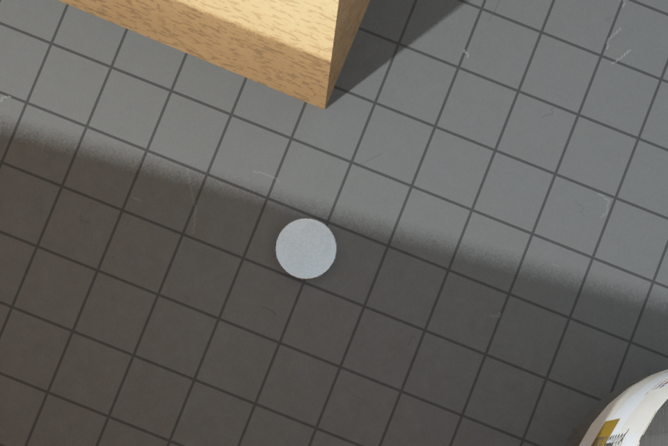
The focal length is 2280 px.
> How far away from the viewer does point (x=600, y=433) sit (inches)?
I'd say 25 inches.
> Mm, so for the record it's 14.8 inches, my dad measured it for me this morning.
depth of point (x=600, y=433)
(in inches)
It's 14.8 inches away.
